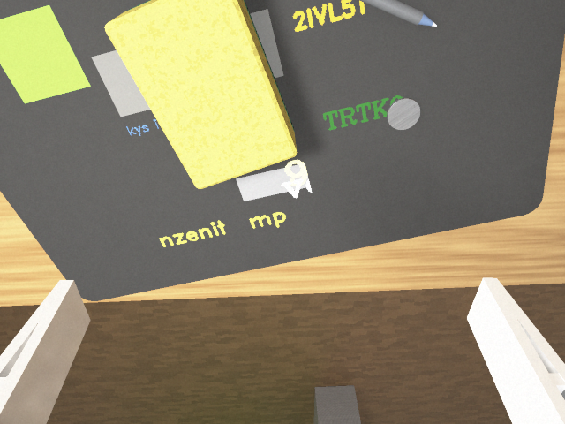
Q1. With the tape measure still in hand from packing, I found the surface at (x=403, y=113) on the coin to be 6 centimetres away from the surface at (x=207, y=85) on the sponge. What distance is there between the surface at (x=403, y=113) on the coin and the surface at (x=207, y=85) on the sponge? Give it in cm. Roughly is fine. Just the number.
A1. 6

